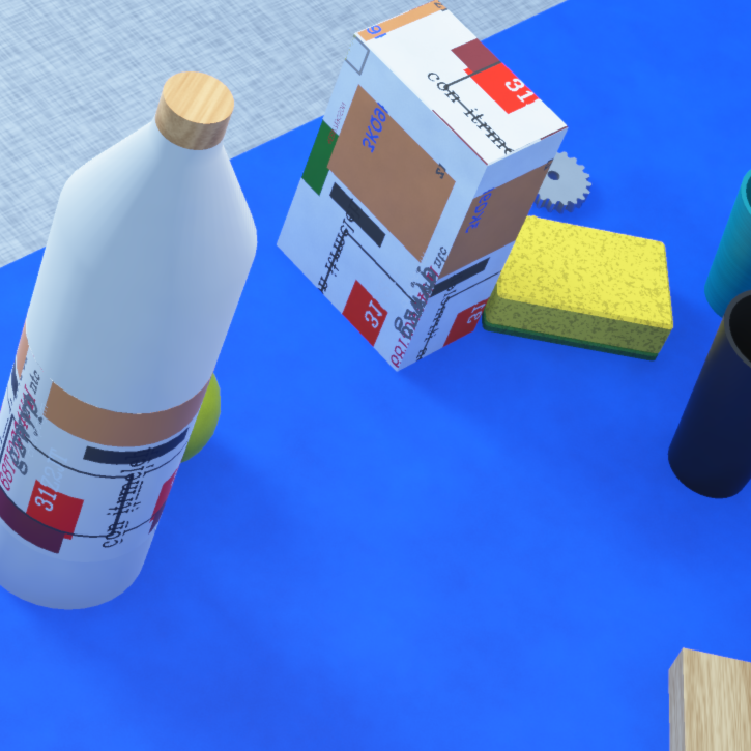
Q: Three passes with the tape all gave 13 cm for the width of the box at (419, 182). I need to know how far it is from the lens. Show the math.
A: Actual size ≈ 13.0 cm (your figure)
Edge pixels: (316, 138), (518, 232)
Apparent size = sqrt((518 - 316)^2 + (232 - 138)^2) = 223 px
Focal length ≈ 2660 px
Distance from the camera = focal length * actual size / apparent size = 2660 * 13.0 / 223 = 155.1 cm
